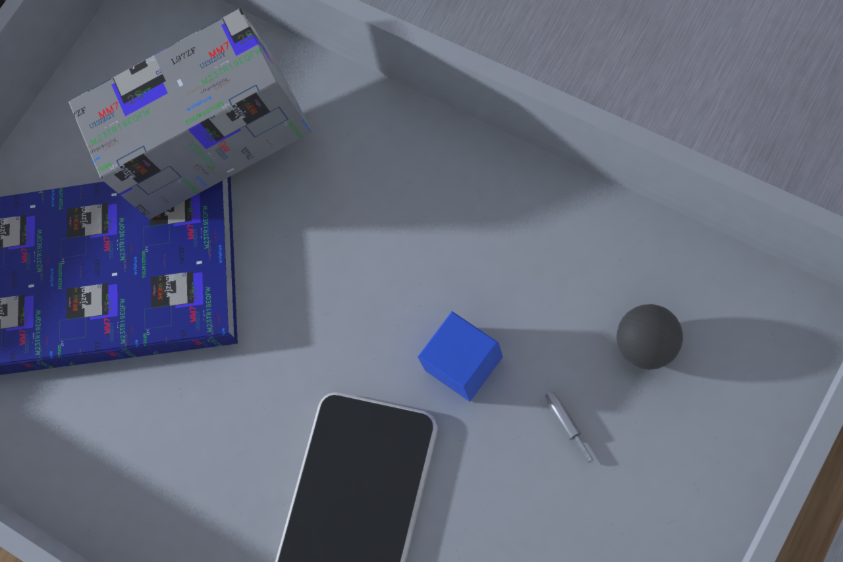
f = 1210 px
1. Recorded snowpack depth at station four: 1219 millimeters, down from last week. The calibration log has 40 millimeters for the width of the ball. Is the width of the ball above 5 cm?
no
